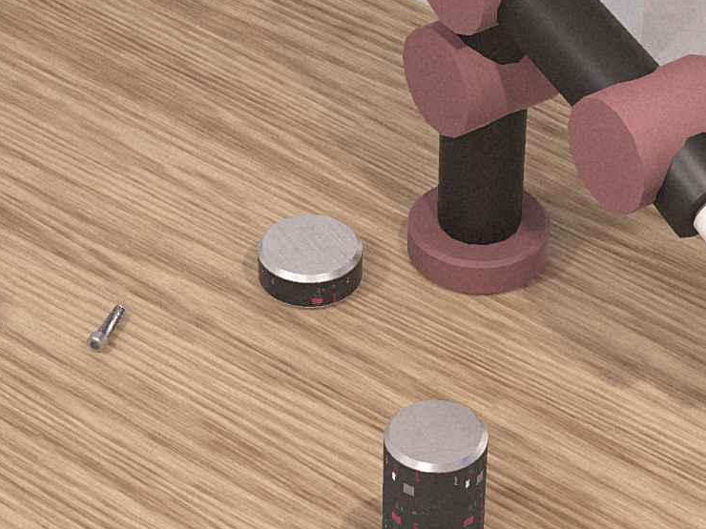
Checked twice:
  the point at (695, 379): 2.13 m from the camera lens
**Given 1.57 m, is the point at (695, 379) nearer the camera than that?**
no

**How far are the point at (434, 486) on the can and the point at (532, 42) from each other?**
It comes to 0.34 m.

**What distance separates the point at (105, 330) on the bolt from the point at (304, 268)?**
0.17 m

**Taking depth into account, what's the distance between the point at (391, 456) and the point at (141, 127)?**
Straight line: 0.57 m.

